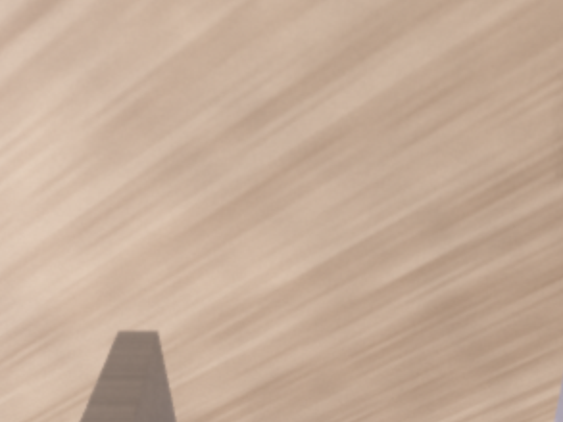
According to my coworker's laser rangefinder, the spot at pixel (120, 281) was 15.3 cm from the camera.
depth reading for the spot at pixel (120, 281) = 15.3 cm
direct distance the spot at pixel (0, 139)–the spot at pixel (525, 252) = 8.8 cm
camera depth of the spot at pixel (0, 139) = 13.5 cm
